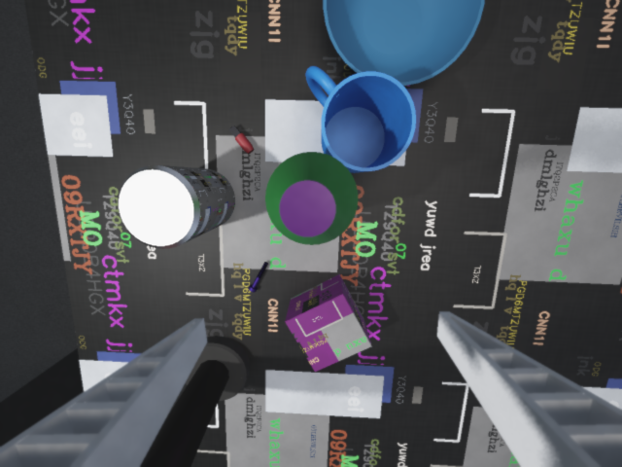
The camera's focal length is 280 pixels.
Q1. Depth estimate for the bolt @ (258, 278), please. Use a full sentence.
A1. The bolt @ (258, 278) is at a depth of 36cm.

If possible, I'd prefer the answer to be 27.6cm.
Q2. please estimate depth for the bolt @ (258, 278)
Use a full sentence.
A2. The camera sees the bolt @ (258, 278) at a depth of 36cm.

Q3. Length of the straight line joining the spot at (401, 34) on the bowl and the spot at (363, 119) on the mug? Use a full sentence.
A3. The segment joining the spot at (401, 34) on the bowl and the spot at (363, 119) on the mug has a length of 9.4cm.

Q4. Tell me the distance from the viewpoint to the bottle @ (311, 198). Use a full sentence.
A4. The range from the camera to the bottle @ (311, 198) is 14.6cm.

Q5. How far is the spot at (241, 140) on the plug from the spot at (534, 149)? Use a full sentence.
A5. The 3D distance between the spot at (241, 140) on the plug and the spot at (534, 149) comes to 34cm.

